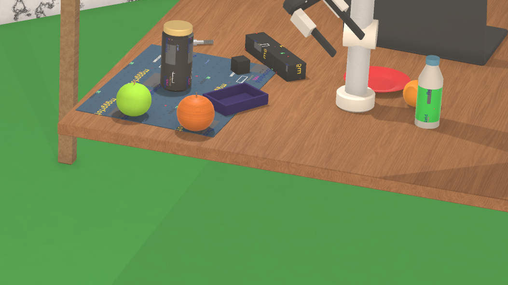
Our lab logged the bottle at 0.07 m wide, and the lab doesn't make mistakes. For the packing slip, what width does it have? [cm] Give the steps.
True span ≈ 7.0 cm (from the question)
Answer: 7.0 cm
